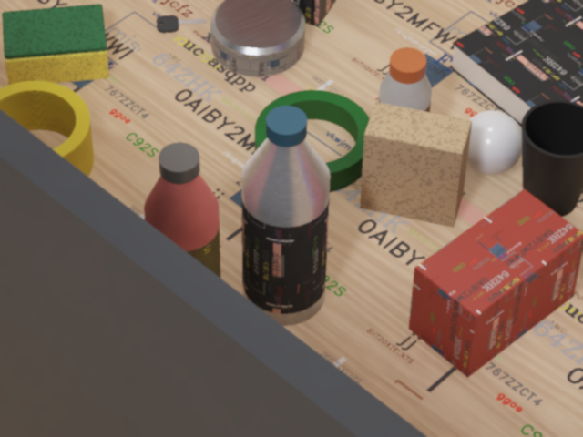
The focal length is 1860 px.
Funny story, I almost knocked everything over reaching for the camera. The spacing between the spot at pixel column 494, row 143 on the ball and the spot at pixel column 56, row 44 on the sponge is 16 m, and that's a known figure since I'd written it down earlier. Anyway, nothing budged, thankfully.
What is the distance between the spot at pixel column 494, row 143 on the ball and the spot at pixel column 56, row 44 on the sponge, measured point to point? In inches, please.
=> It looks closer to 15.6 inches, so I'd double-check that 16 m.
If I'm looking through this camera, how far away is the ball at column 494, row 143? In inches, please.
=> 61.1 inches
